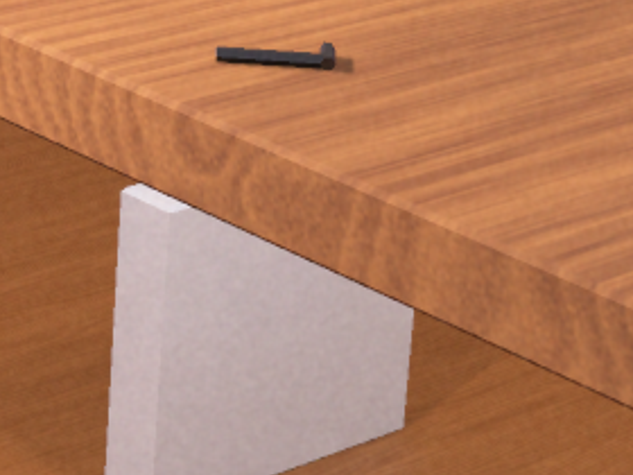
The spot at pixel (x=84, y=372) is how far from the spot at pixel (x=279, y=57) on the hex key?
Approx. 72.5 inches.
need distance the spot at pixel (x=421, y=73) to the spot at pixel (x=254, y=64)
Approx. 2 inches.
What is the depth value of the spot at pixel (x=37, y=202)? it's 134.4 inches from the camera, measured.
134.4 inches.
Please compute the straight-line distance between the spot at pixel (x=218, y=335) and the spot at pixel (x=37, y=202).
Approx. 28.5 inches.
